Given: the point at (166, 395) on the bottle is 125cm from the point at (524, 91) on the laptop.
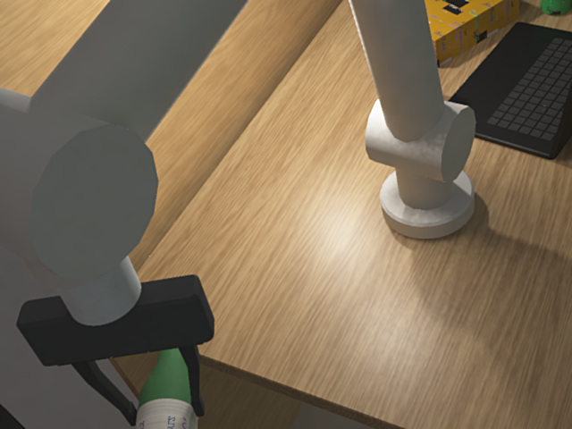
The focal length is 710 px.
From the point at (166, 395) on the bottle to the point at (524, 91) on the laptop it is 125cm.
